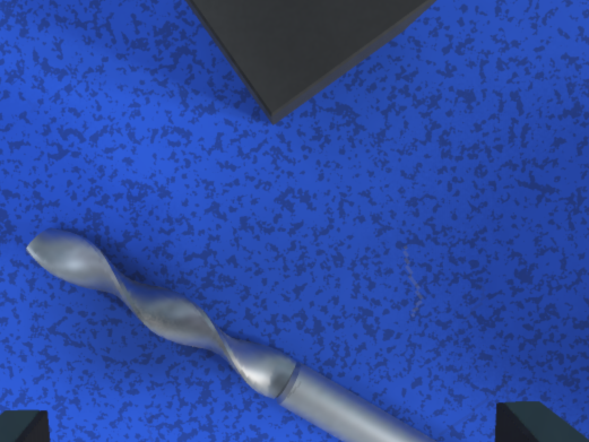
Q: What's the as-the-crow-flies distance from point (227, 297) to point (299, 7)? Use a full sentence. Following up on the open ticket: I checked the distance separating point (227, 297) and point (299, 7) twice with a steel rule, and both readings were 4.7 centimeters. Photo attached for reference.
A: Measured point to point, point (227, 297) and point (299, 7) are 4.7 centimeters apart.
